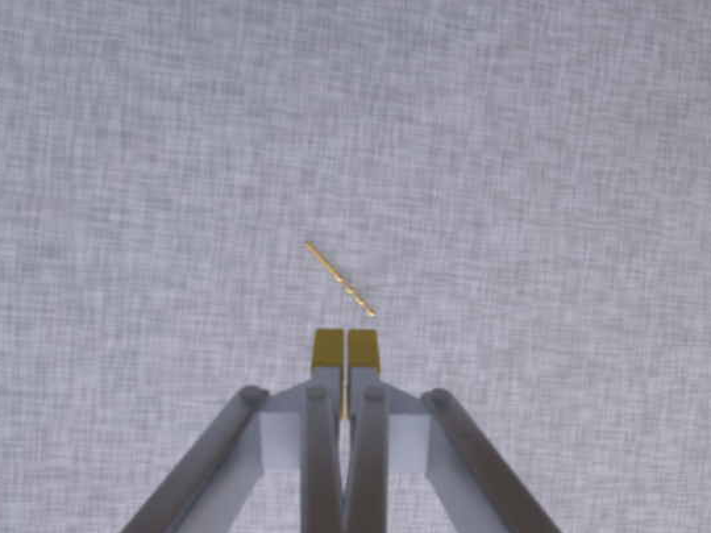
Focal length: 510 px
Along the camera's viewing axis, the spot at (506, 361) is 293 mm out.
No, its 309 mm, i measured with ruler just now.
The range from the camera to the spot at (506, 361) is 309 mm.
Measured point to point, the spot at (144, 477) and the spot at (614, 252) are 300 mm apart.
